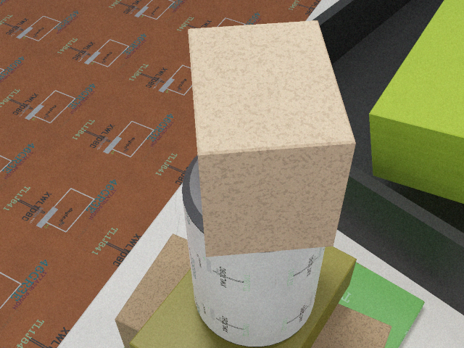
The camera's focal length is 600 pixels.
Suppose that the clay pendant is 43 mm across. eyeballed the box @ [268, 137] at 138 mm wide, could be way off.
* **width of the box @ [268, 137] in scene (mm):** 55
